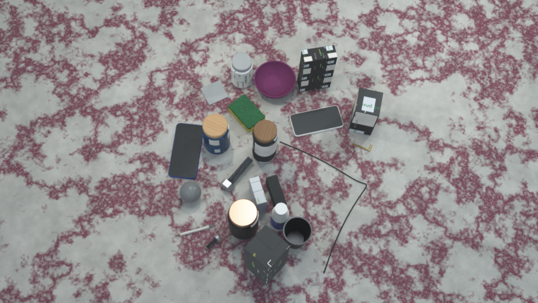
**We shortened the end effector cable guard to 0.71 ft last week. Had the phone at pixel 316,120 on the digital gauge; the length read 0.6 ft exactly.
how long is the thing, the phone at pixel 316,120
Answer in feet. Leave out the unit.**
0.6

